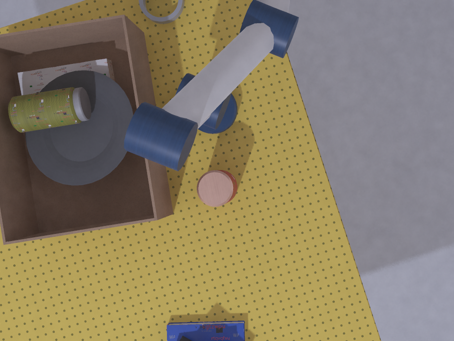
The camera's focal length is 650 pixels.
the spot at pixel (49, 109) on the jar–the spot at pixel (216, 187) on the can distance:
0.37 metres
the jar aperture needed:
0.07 metres
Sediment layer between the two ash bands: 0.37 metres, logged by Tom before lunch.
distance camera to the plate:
1.37 metres
